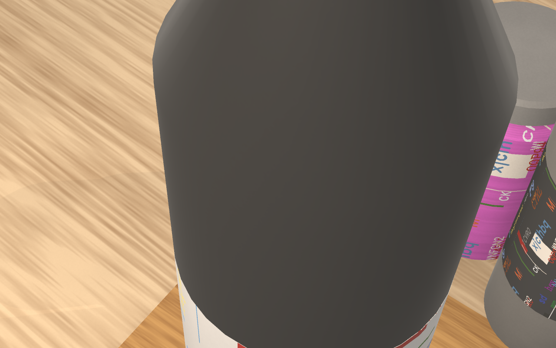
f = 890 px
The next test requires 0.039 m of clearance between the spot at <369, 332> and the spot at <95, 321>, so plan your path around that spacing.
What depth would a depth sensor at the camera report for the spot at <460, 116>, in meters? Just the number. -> 0.19
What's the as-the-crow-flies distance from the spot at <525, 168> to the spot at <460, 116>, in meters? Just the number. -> 0.213
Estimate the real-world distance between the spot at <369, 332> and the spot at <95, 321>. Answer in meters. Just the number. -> 0.225
